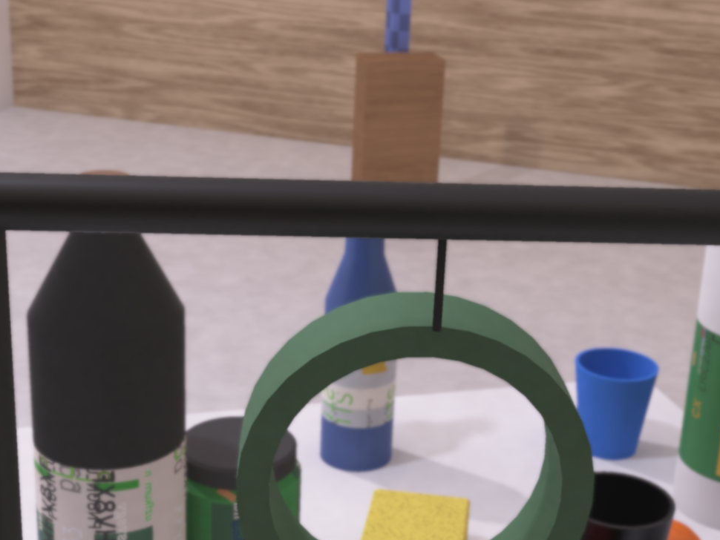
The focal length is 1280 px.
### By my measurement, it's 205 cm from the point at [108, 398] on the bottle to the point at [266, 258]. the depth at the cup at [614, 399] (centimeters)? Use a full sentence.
The z-distance from the camera to the cup at [614, 399] is 79.3 cm.

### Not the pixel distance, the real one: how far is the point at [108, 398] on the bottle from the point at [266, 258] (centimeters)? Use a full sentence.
From the point at [108, 398] on the bottle to the point at [266, 258] it is 205 cm.

